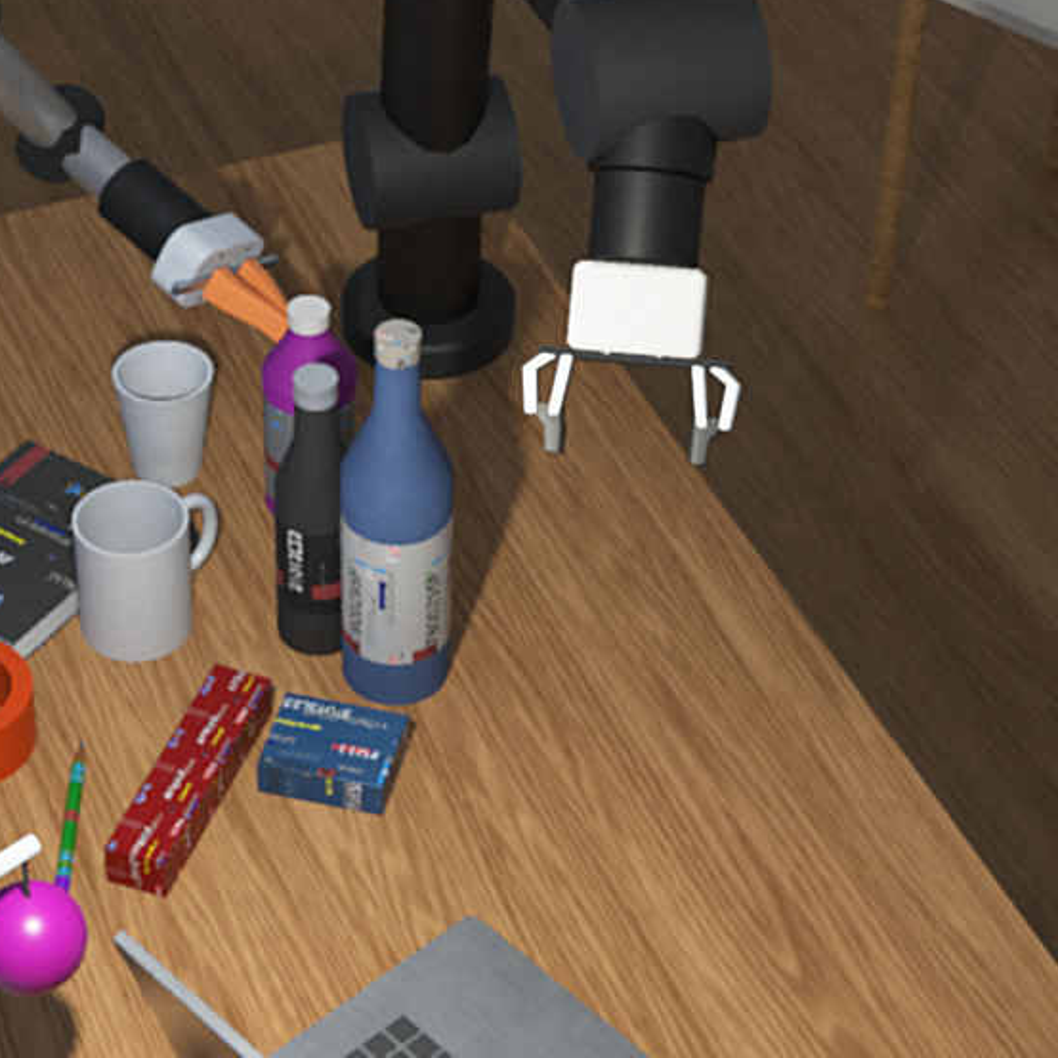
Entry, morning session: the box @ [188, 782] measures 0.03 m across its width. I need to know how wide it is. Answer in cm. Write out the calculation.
Actual size ≈ 3.0 cm (as stated)
There's nothing to calculate: the width is 3.0 cm.
